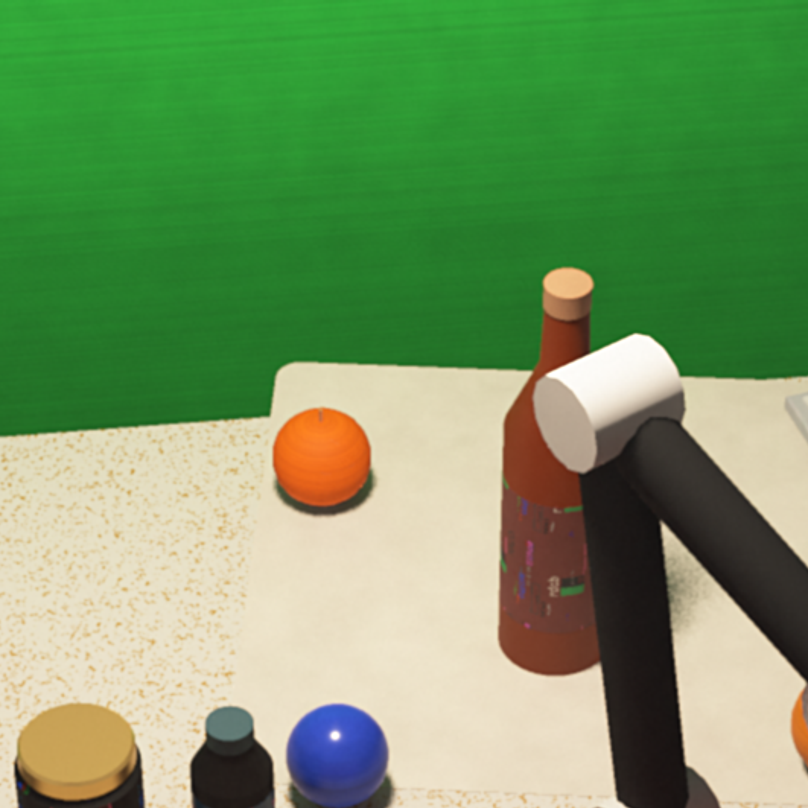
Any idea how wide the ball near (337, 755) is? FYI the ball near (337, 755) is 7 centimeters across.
7 centimeters.

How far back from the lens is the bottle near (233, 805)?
About 222 centimeters.

